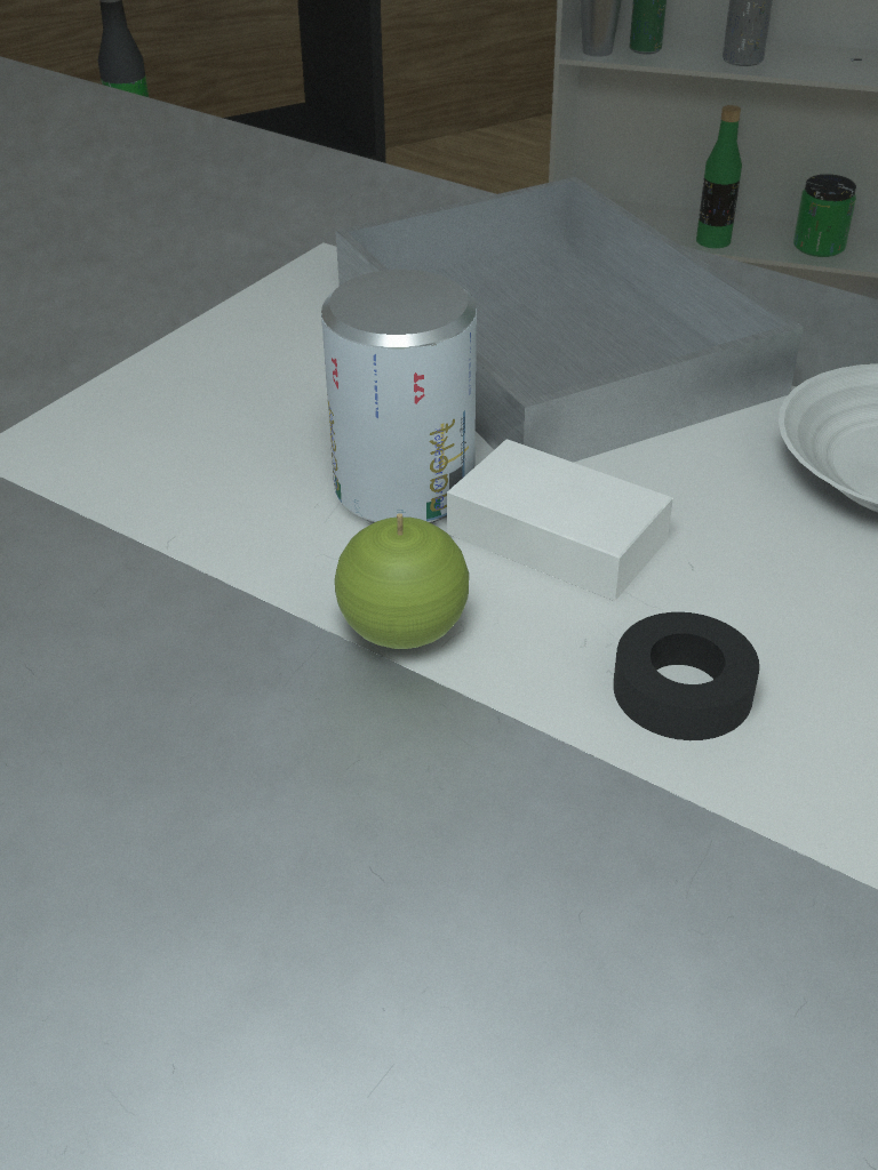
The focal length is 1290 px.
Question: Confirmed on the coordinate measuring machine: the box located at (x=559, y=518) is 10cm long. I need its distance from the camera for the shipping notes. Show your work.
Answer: Physical size = 10.0 cm, as given
Endpoints: (464, 477), (655, 554)
Size in the image = √((655 − 464)² + (554 − 477)²) = 206 px
Distance from the camera = focal length × physical size ÷ size in the image = 1290 × 10.0 ÷ 206 = 62.6 cm
